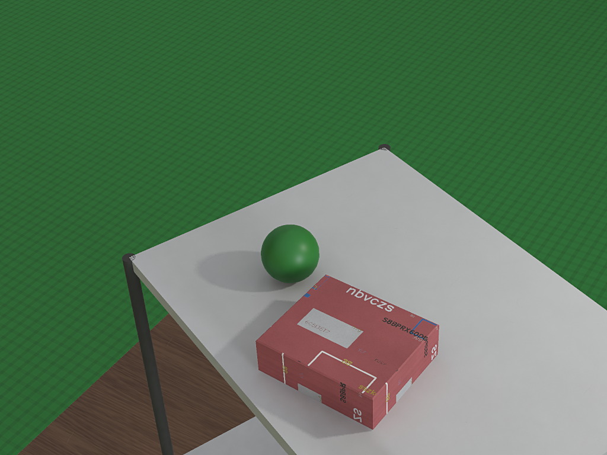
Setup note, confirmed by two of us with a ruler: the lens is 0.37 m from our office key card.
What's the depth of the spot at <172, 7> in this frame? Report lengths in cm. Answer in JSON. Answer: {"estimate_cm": 376.2}
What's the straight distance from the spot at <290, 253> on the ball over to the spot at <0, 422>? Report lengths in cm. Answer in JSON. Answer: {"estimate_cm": 173.3}
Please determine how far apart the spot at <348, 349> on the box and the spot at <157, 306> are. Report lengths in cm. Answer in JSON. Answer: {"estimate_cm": 192.6}
